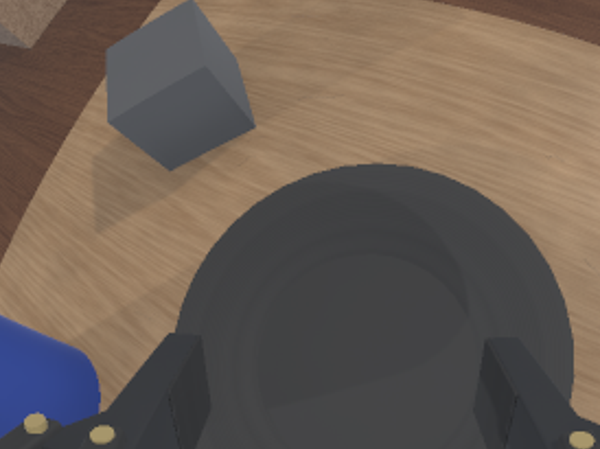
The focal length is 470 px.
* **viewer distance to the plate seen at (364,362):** 0.174 metres
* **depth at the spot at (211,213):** 0.228 metres
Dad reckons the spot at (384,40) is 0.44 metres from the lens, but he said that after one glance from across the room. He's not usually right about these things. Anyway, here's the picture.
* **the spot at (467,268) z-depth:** 0.168 metres
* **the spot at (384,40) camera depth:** 0.229 metres
